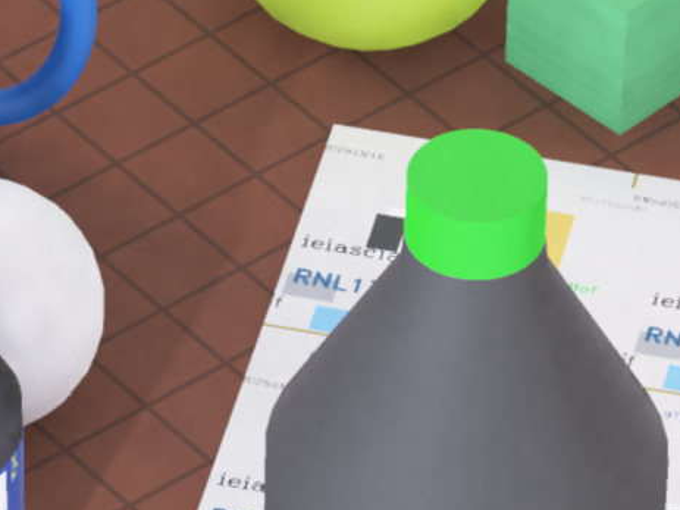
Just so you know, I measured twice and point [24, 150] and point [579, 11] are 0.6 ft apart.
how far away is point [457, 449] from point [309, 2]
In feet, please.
1.8 ft
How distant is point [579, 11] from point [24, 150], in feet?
0.6 ft
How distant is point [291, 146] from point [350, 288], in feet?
0.2 ft
